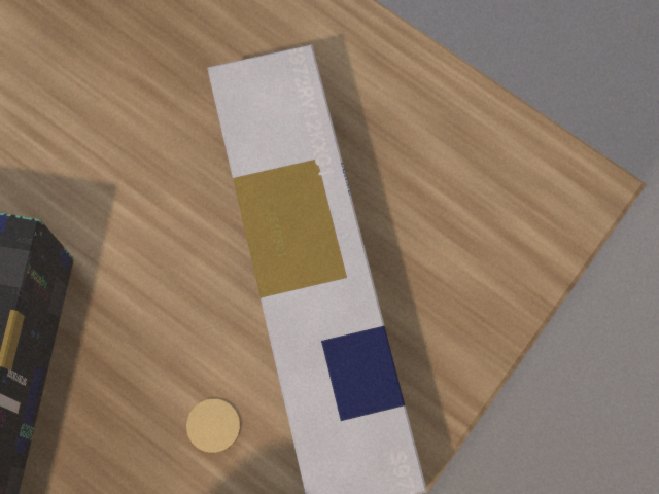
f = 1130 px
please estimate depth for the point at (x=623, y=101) 134.3 cm
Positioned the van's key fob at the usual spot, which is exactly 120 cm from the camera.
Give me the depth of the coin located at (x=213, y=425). 45.6 cm
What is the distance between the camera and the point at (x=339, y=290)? 43.4 cm
